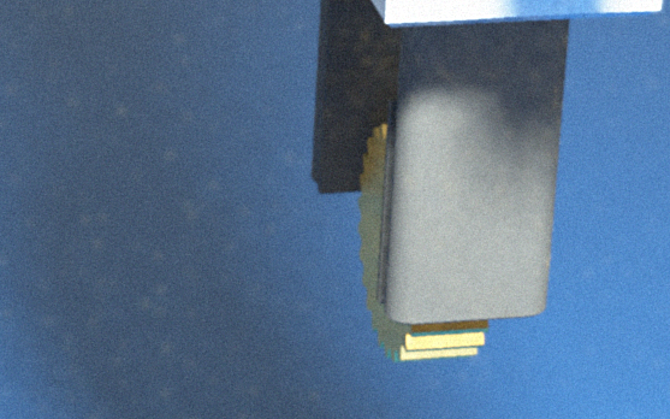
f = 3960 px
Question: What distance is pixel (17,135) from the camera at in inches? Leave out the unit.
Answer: 37

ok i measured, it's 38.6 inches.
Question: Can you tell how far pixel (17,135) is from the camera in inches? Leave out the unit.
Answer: 38.6

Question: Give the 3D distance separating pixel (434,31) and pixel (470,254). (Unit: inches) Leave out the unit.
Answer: 1.2

